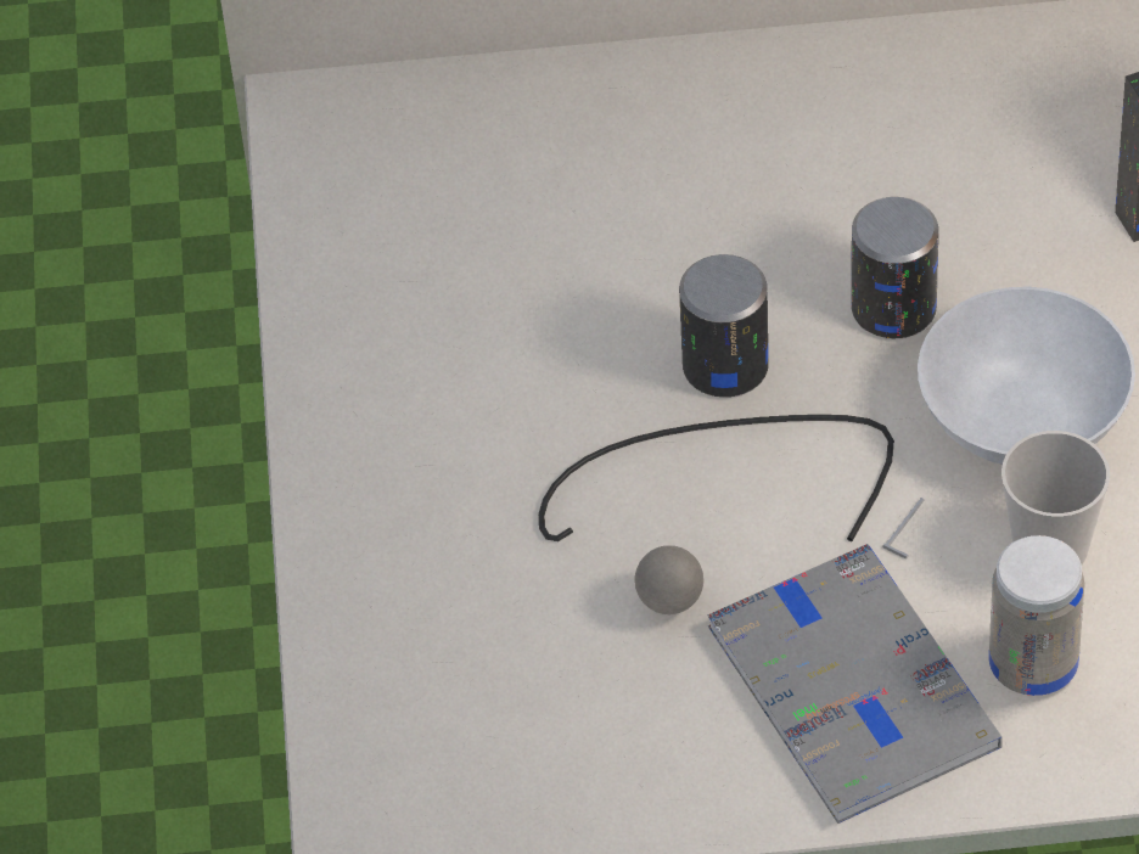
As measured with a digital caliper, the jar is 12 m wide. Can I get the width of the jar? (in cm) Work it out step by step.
12 m can't be right, so I'll go by the picture.
Depth: about 360.8 cm
Edges: (990, 613), (1081, 617)
Apparent span = sqrt((1081 - 990)^2 + (617 - 613)^2) = 91 px
Focal length: about 4530 px
True span = depth * apparent span / focal length = 360.8 * 91 / 4530 = 7.2 cm
